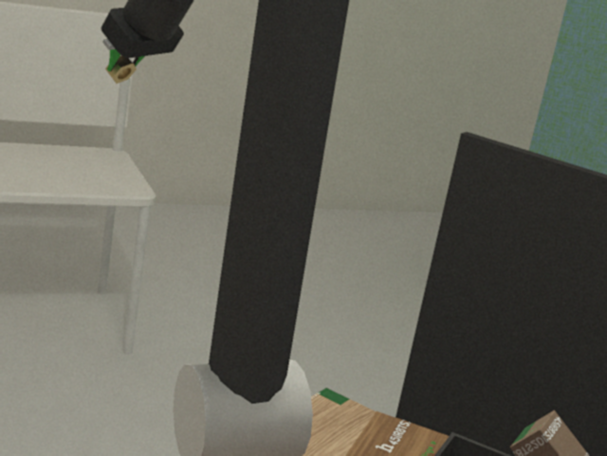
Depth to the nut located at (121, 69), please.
around 48.4 inches

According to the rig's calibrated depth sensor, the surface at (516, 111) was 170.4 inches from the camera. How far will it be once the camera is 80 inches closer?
90.4 inches

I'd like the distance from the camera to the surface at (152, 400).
around 98 inches

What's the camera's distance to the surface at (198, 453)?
around 31.5 inches

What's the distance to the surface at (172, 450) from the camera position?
around 90.4 inches

